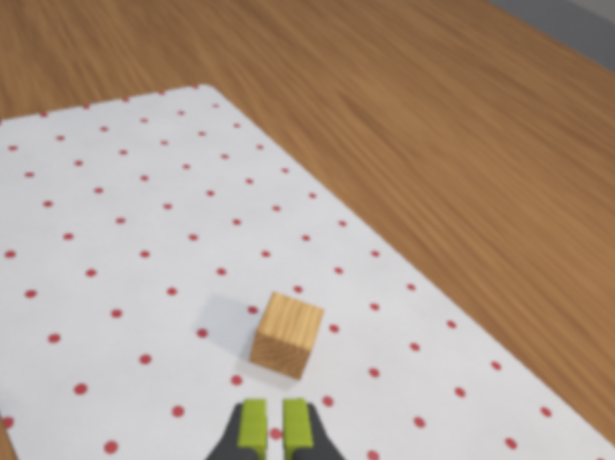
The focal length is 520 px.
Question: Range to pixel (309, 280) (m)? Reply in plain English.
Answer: Looks like 0.319 meters.

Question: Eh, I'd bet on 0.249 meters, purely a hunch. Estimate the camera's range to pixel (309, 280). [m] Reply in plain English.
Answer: Roughly 0.319 meters from the viewpoint.

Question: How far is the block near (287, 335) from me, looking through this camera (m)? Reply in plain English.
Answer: It's about 0.249 meters away.

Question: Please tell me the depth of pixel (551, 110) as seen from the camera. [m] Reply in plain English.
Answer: It's roughly 0.585 meters from the lens.

